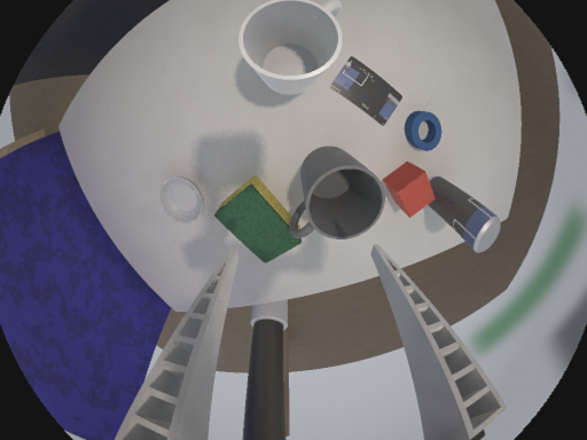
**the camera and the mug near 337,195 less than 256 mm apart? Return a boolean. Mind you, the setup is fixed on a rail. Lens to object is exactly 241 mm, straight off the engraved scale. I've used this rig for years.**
True.

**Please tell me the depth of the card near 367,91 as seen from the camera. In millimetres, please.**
Around 175 mm.

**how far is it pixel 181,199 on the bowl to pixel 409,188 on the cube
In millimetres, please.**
Around 293 mm.

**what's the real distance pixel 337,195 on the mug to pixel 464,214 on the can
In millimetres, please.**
Around 162 mm.

